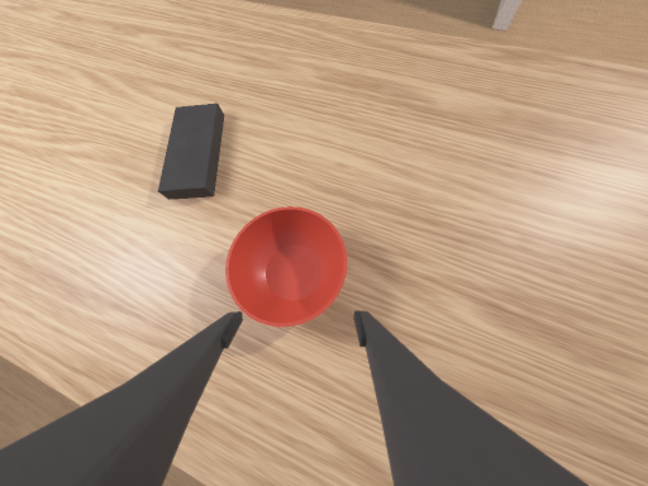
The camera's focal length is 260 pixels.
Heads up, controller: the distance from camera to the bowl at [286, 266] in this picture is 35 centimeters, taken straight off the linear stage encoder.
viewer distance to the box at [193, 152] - 40 centimeters
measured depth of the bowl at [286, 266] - 35 centimeters
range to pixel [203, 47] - 52 centimeters
